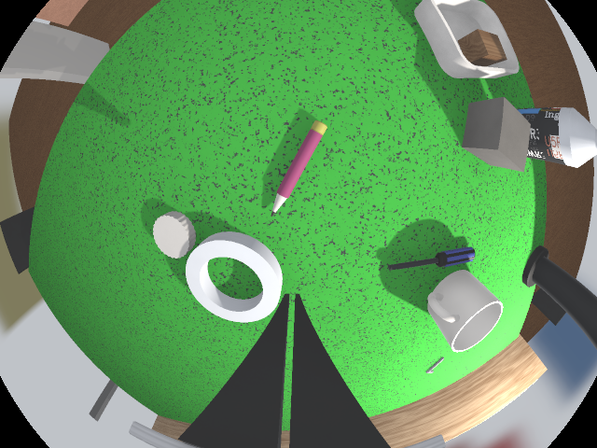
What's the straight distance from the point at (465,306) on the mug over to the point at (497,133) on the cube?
194 millimetres.
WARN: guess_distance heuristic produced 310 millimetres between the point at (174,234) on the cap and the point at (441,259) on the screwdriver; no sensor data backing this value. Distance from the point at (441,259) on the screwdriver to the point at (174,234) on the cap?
311 millimetres.
